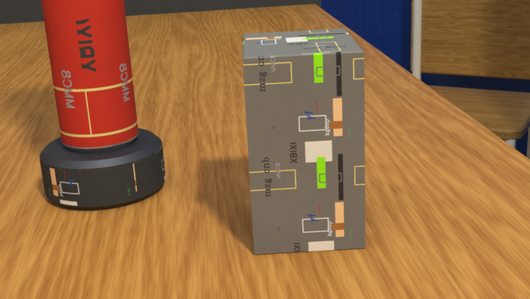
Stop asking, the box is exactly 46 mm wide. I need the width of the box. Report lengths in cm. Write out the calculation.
Real span ≈ 4.6 cm (as stated)
No estimate is needed, so the answer is 4.6 cm.
